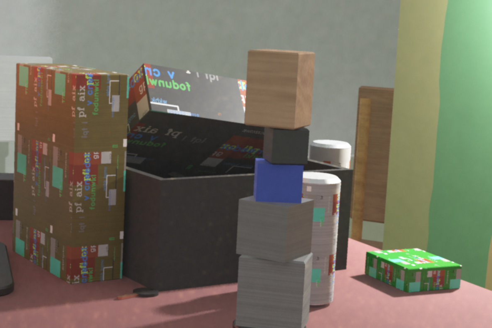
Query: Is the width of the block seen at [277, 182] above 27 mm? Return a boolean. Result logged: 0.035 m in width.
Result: True
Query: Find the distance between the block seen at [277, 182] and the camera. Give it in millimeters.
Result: ~786 mm.
